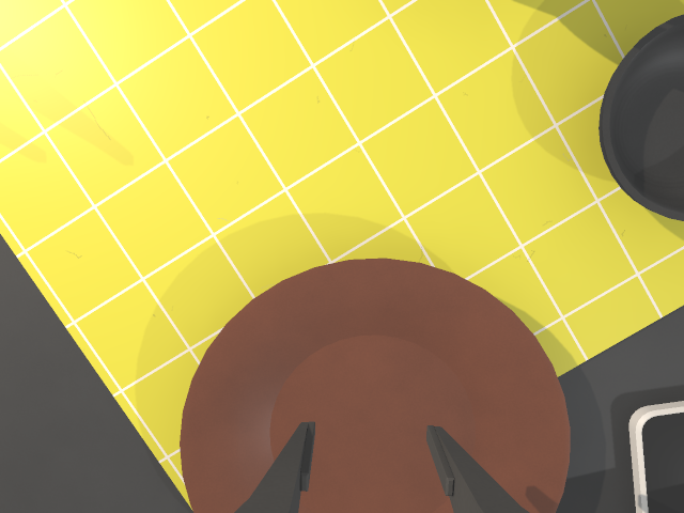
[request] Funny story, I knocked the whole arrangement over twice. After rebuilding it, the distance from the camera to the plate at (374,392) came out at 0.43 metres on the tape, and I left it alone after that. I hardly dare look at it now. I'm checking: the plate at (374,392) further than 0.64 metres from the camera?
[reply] no
